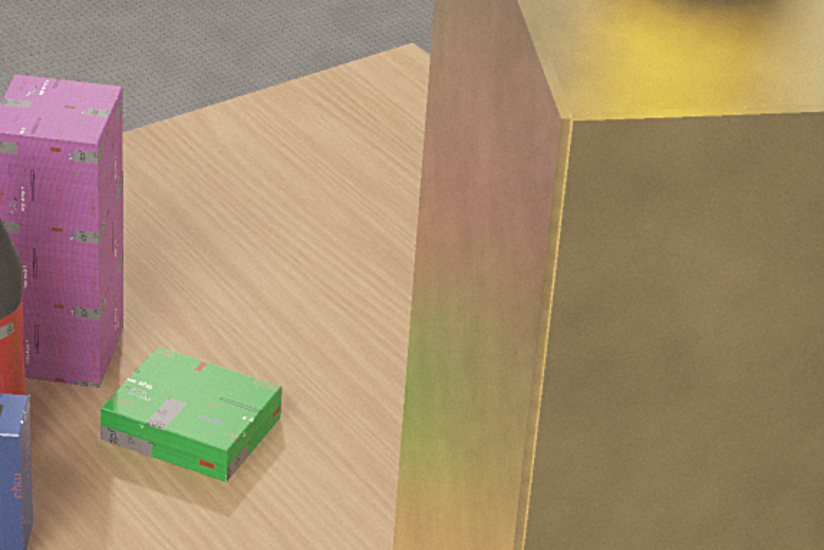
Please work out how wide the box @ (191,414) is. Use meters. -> Approx. 0.1 m
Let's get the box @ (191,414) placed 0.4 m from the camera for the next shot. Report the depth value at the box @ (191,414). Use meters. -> Approx. 1.69 m
